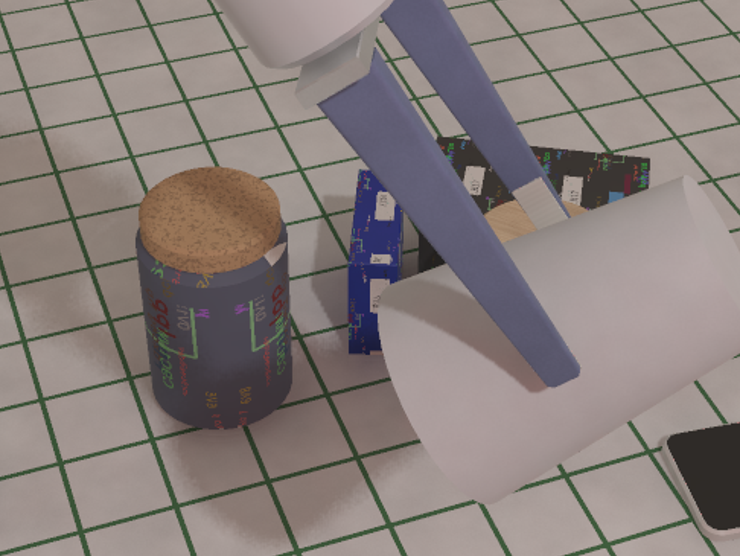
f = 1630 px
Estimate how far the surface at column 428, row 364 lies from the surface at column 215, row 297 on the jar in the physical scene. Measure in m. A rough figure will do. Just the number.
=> 0.32
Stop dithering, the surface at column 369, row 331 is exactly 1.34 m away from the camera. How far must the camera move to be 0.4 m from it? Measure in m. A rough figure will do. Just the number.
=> 0.94
